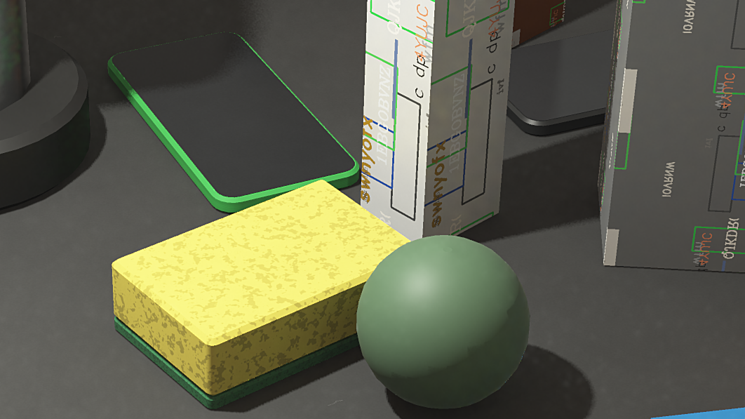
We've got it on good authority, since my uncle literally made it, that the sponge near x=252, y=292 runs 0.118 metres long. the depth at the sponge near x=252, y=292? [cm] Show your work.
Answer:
Physical size ≈ 11.8 cm (as stated)
Opposite edges: (135, 346), (408, 239)
Size in pixels = √((408 − 135)² + (346 − 239)²) = 293 px
Focal length ≈ 2170 px
Distance = focal length × physical size ÷ size in pixels = 2170 × 11.8 ÷ 293 = 87.4 cm
